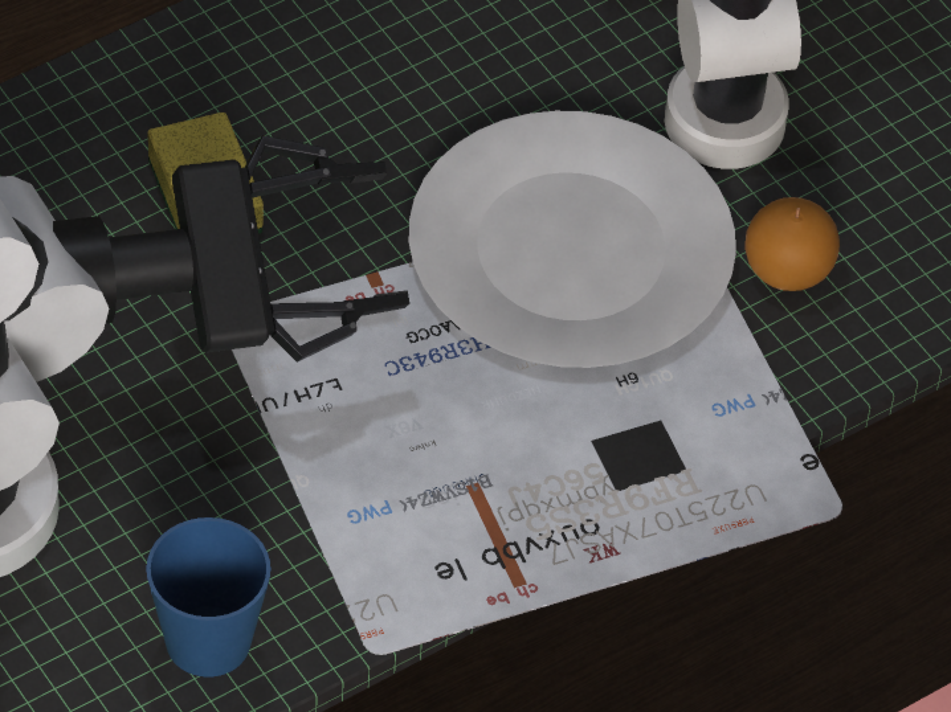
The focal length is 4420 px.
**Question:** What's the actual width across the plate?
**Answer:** It measures about 0.8 ft.

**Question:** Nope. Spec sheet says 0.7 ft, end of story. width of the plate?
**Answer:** 0.7 ft, going by the figure you gave.

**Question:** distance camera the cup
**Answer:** Depth: 8.9 ft.

